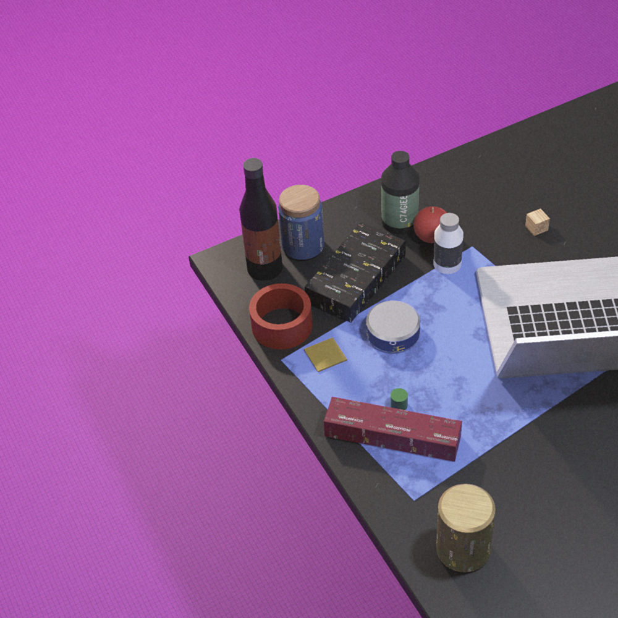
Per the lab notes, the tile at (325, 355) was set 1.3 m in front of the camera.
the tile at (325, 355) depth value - 1.3 m
